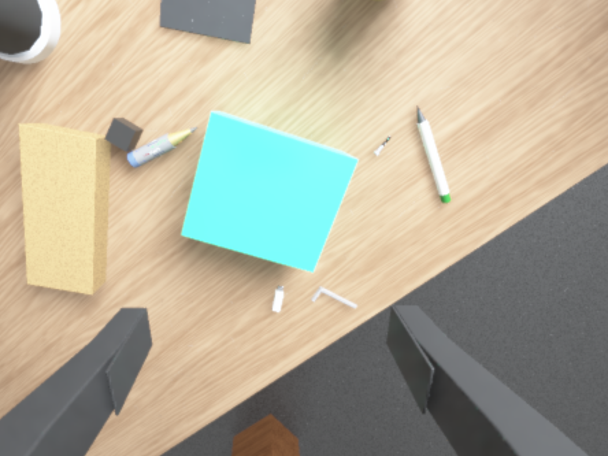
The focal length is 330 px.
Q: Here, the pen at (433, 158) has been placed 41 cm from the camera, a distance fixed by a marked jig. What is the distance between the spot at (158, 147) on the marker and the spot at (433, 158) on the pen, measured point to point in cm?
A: Straight line: 31.8 cm.
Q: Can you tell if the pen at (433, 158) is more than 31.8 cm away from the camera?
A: Yes.
